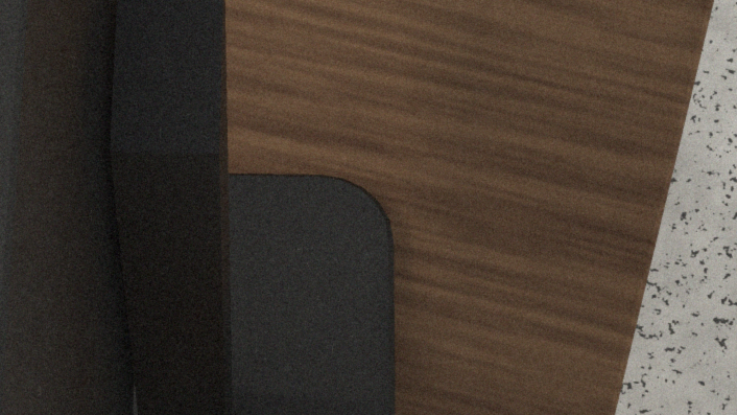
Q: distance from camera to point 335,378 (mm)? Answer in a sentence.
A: Point 335,378 has a depth from the camera of 849mm.
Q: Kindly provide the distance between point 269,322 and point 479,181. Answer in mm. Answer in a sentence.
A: Going straight from point 269,322 to point 479,181 covers 95mm.
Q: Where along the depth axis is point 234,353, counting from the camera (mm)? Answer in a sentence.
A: The camera sees point 234,353 at a depth of 851mm.
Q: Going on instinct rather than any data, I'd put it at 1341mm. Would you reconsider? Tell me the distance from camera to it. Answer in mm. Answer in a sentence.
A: Relative to the camera, point 234,353 sits at a depth of 851mm.
